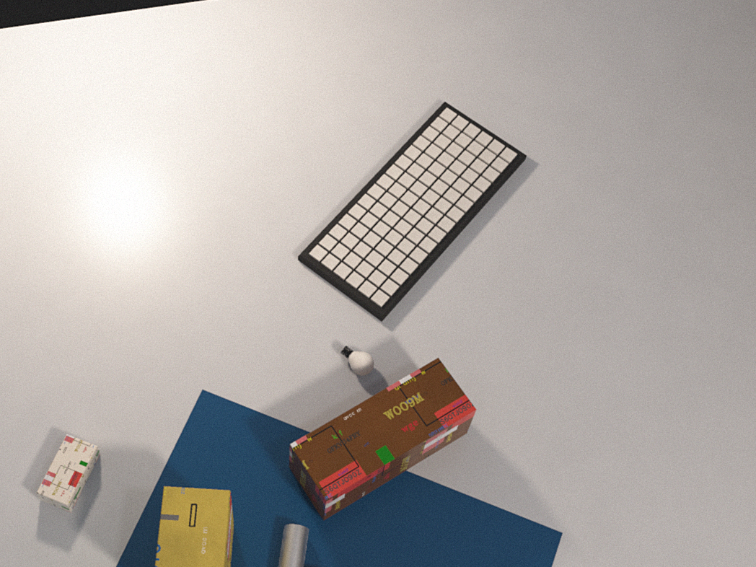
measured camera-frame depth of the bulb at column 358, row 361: 141 centimetres
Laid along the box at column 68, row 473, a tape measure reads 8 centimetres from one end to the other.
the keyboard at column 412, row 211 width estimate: 14 centimetres
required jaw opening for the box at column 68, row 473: 5 centimetres
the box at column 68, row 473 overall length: 8 centimetres
